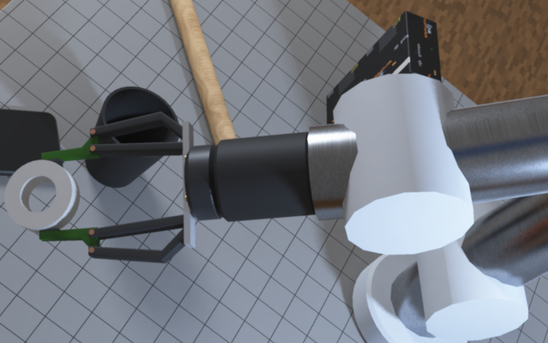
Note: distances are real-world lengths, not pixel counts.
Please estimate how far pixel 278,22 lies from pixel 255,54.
~3 inches
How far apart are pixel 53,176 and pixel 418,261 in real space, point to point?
~15 inches
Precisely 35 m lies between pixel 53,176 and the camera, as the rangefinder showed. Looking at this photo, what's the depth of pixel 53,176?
That 35 m doesn't fit this picture. I'd estimate 35 inches.
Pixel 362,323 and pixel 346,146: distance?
~13 inches
